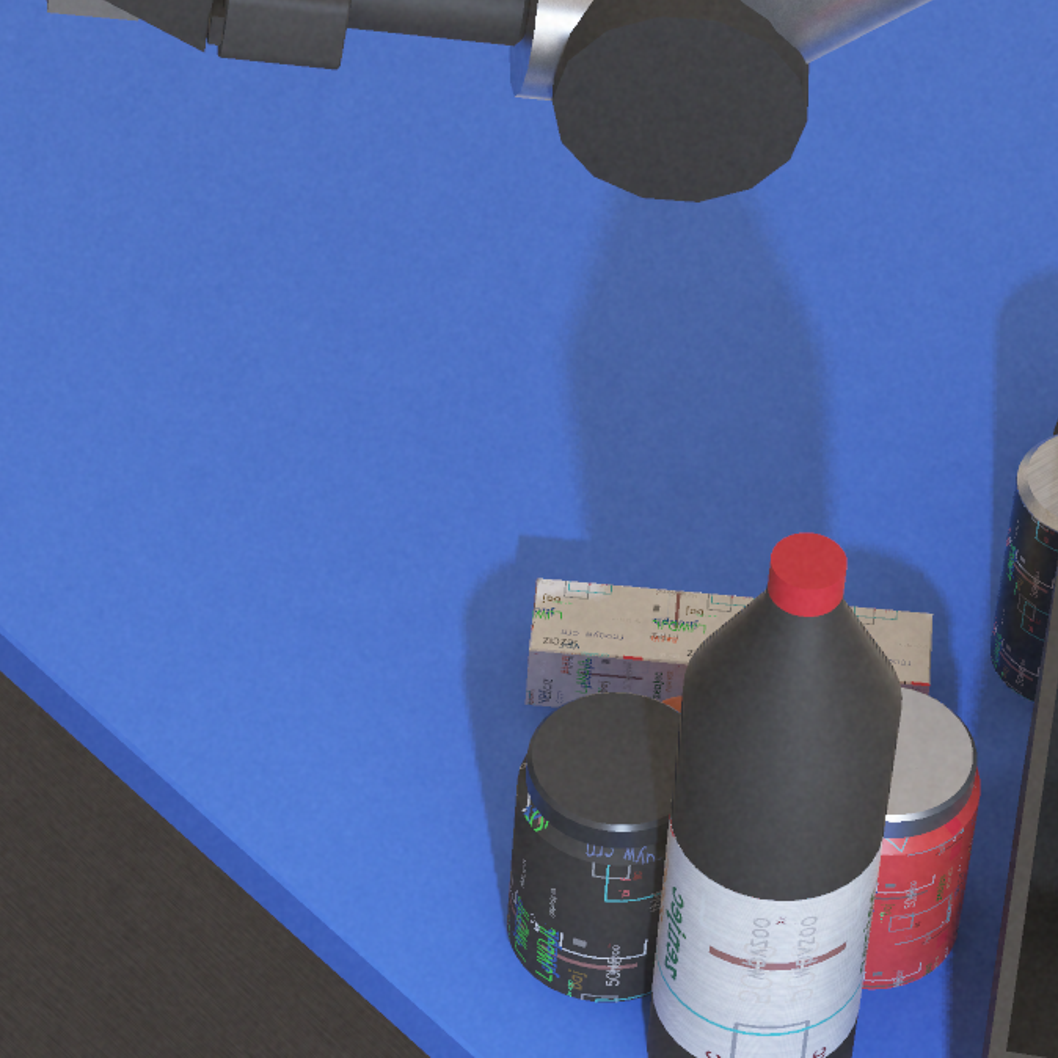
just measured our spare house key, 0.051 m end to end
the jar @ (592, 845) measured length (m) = 0.13
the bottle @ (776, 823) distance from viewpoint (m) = 2.41
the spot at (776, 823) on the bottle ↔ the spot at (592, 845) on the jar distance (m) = 0.14
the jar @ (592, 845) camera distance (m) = 2.52
